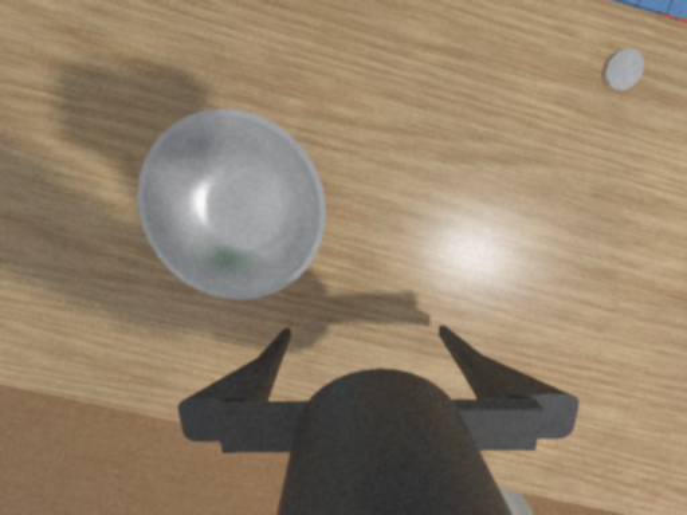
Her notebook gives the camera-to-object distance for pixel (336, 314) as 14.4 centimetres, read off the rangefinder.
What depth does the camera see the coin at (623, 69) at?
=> 11.7 centimetres
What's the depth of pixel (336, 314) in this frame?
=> 14.4 centimetres
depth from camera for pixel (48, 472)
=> 104.4 centimetres
